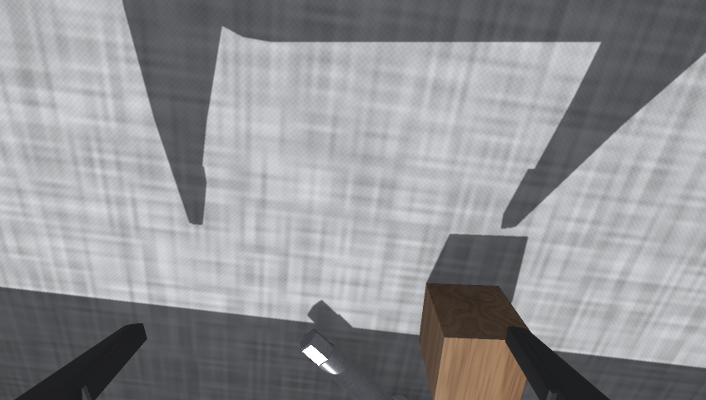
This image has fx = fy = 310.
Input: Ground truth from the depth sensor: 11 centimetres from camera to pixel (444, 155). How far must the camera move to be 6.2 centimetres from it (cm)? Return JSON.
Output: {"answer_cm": 4.8}
